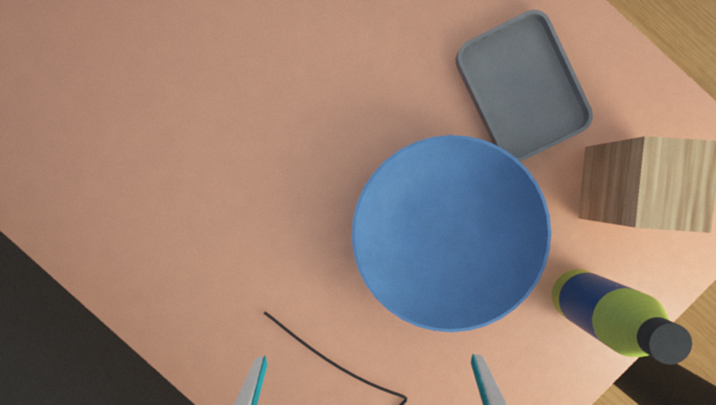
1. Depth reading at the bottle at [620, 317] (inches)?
About 11.8 inches
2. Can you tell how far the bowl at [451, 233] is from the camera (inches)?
About 15.3 inches
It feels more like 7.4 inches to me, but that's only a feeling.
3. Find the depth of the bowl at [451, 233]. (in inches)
About 15.3 inches
